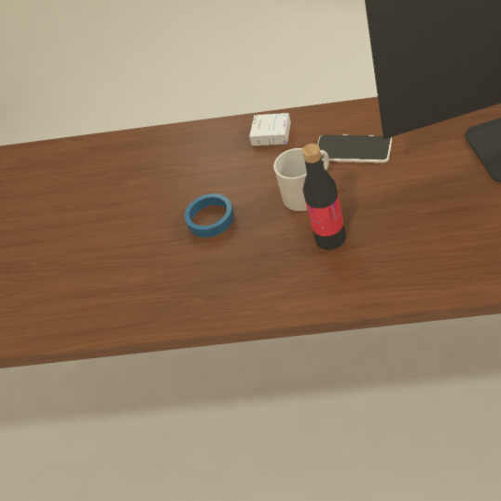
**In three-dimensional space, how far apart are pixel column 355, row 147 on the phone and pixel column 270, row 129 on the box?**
Measured in 3D, the distance from pixel column 355, row 147 on the phone to pixel column 270, row 129 on the box is 0.6 ft.

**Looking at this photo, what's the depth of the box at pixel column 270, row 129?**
Along the camera's viewing axis, the box at pixel column 270, row 129 is 5.5 ft out.

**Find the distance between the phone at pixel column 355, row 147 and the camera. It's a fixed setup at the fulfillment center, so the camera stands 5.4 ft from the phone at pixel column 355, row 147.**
The scene depth at the phone at pixel column 355, row 147 is 5.4 ft.

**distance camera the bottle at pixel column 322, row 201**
Relative to the camera, the bottle at pixel column 322, row 201 sits at a depth of 4.5 ft.

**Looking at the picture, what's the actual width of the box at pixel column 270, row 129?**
Measured across, the box at pixel column 270, row 129 comes to 0.3 ft.

